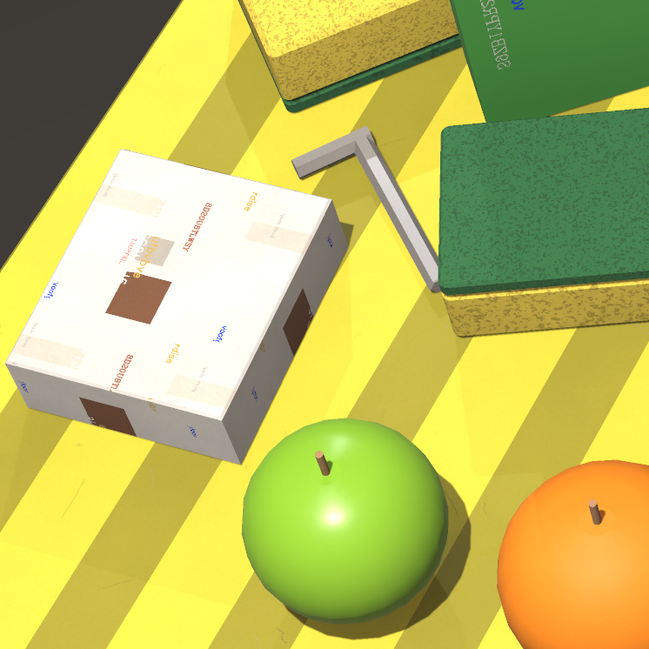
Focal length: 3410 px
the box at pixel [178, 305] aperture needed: 8.1 centimeters.
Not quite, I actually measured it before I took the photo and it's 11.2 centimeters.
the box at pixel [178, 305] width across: 11.2 centimeters.
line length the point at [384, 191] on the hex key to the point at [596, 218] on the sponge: 11.6 centimeters.
